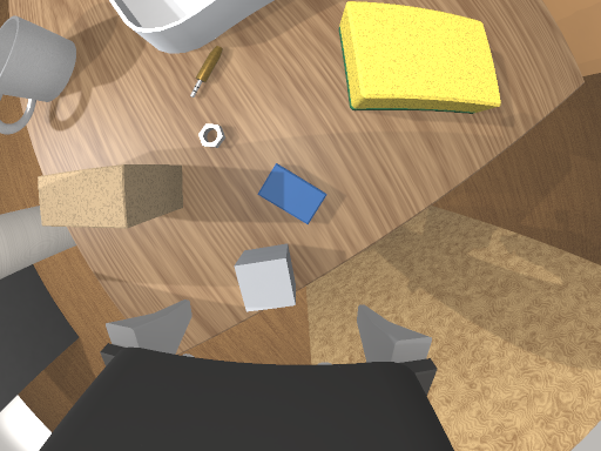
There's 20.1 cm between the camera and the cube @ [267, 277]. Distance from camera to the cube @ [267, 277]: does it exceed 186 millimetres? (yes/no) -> yes
